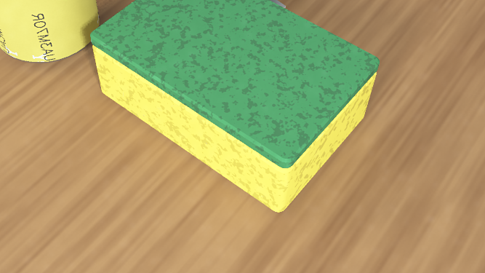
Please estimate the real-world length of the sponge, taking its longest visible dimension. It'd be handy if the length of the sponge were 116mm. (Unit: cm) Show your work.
Distance from the camera ≈ 28.1 cm
Edges: (133, 1), (339, 144)
Apparent span = √((339 - 133)² + (144 - 1)²) = 251 px
Focal length ≈ 630 px
Real span = distance from the camera × apparent span / focal length = 28.1 × 251 / 630 = 11.2 cm
